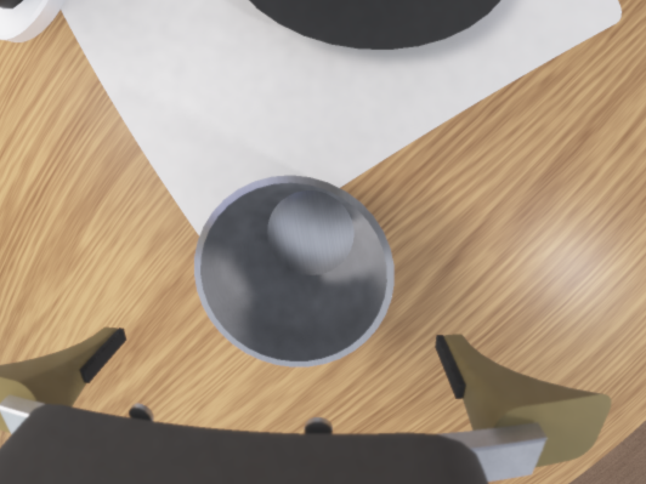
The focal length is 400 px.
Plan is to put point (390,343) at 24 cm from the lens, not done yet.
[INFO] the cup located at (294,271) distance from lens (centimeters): 25.2
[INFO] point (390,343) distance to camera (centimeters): 26.5
